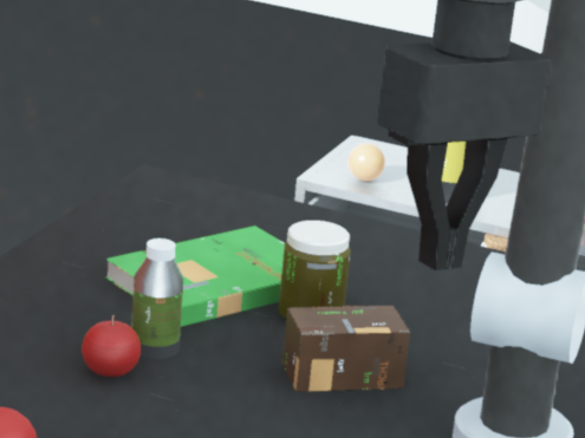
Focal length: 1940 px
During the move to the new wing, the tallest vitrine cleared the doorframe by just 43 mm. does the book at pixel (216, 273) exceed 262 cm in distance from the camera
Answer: No
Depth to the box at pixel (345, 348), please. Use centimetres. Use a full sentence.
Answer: The distance between the lens and the box at pixel (345, 348) is 202 cm.
